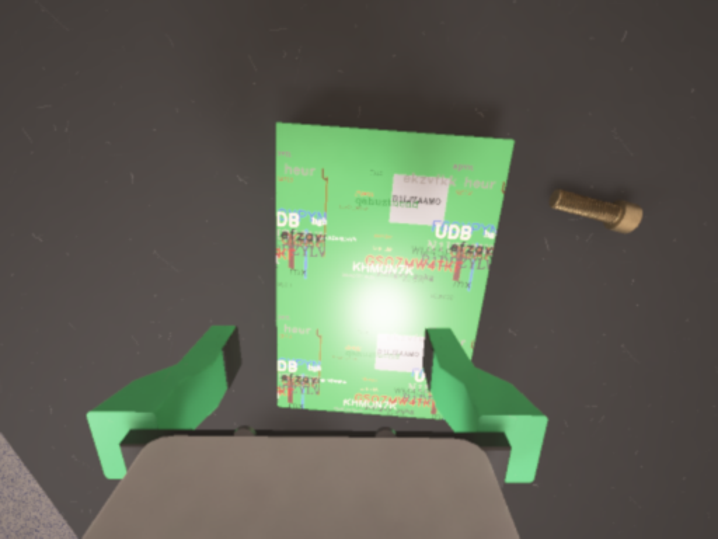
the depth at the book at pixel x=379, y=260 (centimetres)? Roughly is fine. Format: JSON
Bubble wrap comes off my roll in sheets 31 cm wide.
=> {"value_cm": 22}
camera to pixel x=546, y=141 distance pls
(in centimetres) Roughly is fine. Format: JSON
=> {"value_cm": 23}
